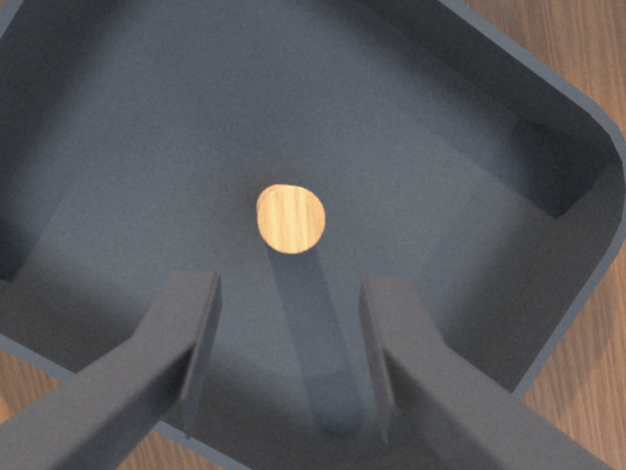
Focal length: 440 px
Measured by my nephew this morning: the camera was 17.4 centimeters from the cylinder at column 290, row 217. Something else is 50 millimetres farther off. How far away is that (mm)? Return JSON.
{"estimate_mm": 224}
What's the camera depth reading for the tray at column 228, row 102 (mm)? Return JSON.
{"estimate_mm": 242}
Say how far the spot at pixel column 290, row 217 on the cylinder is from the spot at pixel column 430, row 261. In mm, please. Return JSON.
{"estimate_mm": 126}
